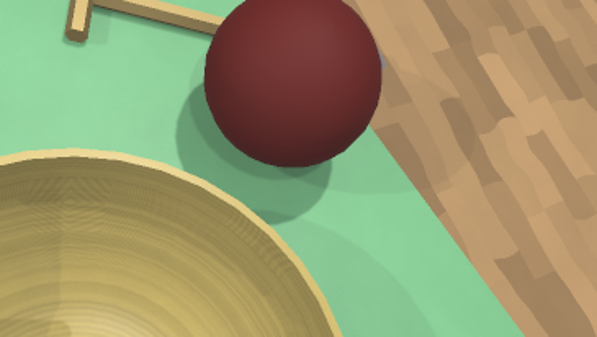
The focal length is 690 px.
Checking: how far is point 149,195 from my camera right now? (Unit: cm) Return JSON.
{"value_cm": 24.2}
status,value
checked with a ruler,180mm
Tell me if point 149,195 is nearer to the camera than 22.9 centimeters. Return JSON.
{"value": true}
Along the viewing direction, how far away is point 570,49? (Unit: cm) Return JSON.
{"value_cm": 32.6}
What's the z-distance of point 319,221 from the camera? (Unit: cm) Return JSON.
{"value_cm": 23.2}
